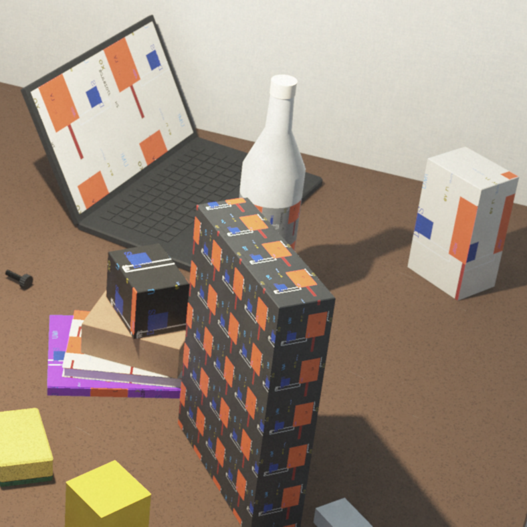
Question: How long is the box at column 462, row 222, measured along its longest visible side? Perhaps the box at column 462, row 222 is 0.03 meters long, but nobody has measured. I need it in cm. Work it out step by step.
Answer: Depth ≈ 176.7 cm
Endpoints: (445, 291), (476, 153)
Size in the image = √((476 − 445)² + (291 − 153)²) = 141 px
Focal length ≈ 1380 px
Real size = depth × size in the image / focal length = 176.7 × 141 / 1380 = 18.1 cm
